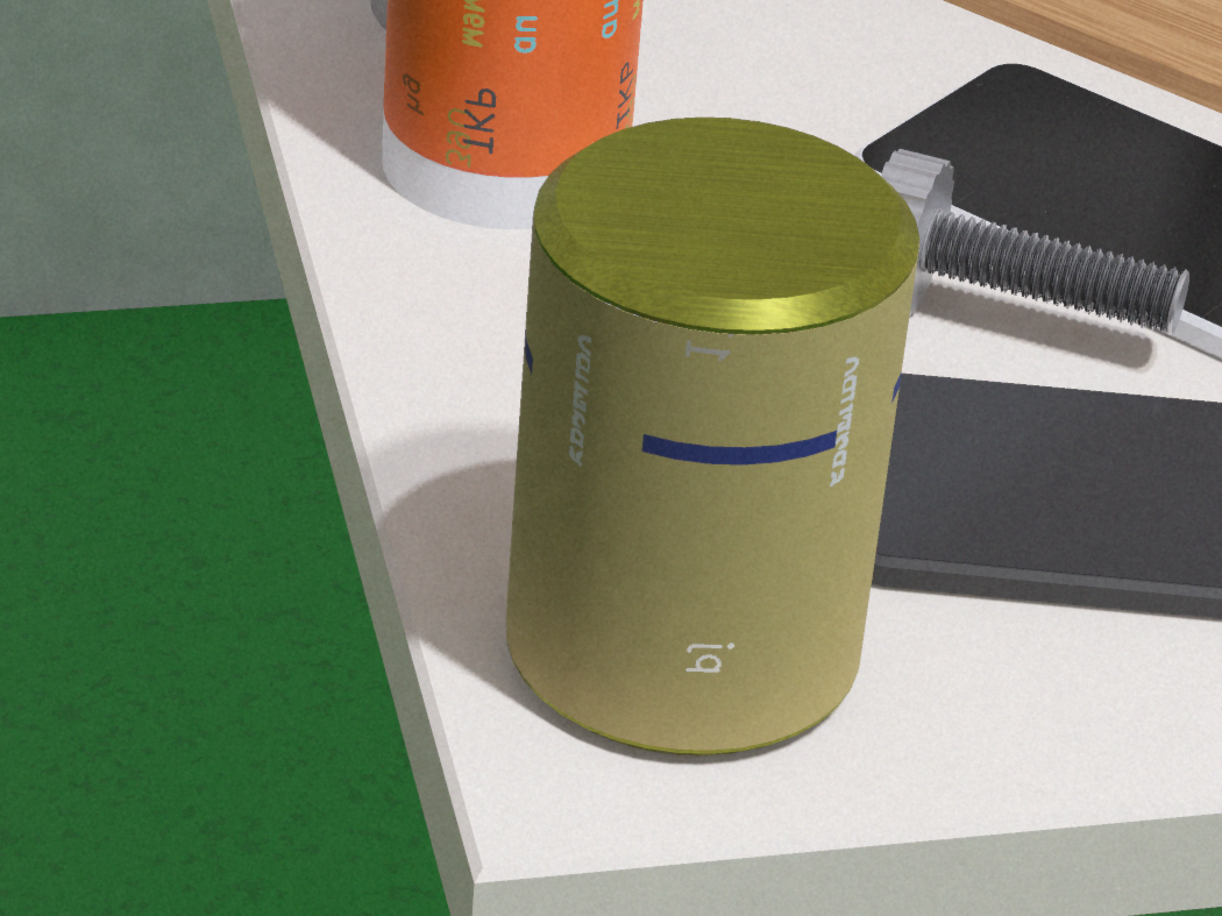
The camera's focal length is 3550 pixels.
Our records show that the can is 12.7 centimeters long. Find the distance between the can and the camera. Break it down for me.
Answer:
True size: about 12.7 cm (your figure)
Endpoints: (651, 751), (742, 118)
Size in pixels = sqrt((742 - 651)^2 + (751 - 118)^2) = 640 px
Distance = focal length * true size / size in pixels = 3550 * 12.7 / 640 = 70.4 cm
